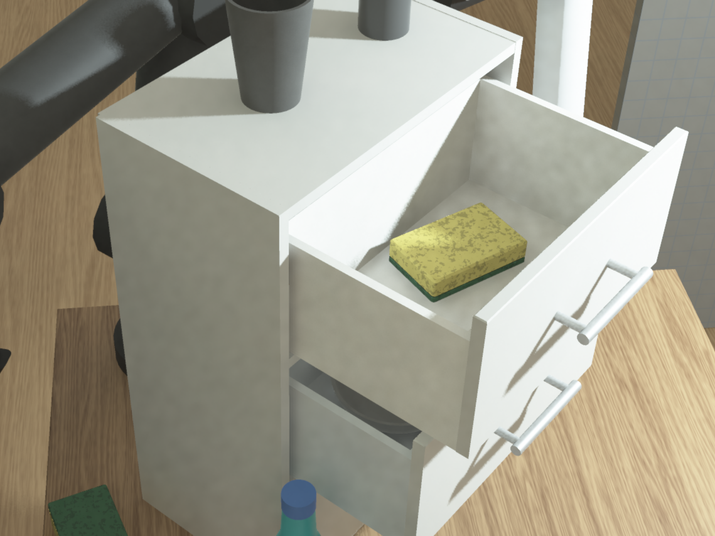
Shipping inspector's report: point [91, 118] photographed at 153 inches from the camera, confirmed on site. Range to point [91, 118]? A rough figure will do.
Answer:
153 inches
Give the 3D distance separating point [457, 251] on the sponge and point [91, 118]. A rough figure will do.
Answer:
110 inches
